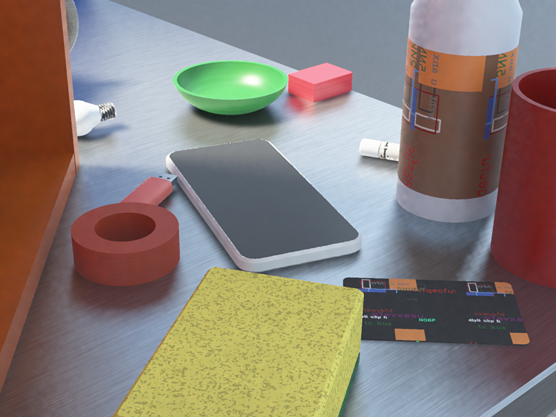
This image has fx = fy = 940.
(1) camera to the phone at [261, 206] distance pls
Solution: around 54.1 centimeters
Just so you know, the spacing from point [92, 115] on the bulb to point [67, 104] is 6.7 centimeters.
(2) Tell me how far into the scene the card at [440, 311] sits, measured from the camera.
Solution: around 45.8 centimeters
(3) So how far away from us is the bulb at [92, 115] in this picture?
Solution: around 63.6 centimeters
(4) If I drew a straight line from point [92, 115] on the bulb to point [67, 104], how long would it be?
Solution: 6.7 centimeters
